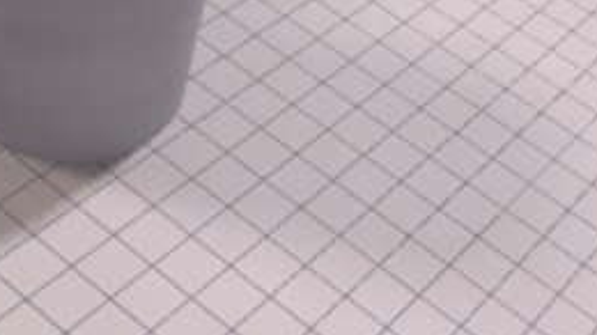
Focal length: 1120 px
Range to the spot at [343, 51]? Approx. 28.1 centimeters.
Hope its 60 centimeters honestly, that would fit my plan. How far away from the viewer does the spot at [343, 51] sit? Approx. 28.1 centimeters.
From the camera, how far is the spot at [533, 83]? Approx. 28.1 centimeters.
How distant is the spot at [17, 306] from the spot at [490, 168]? Approx. 10.8 centimeters.
